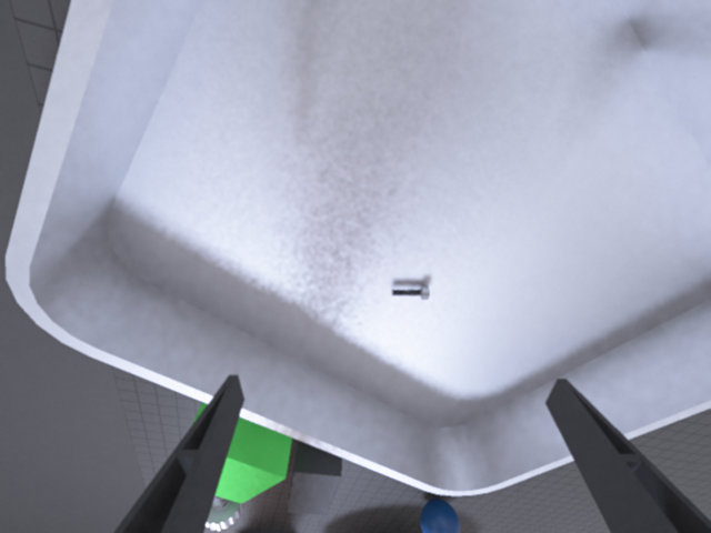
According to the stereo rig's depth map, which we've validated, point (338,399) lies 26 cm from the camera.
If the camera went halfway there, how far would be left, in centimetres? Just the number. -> 13
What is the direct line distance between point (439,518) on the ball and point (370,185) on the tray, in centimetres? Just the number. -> 42.2
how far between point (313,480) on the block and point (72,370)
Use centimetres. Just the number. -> 169.3
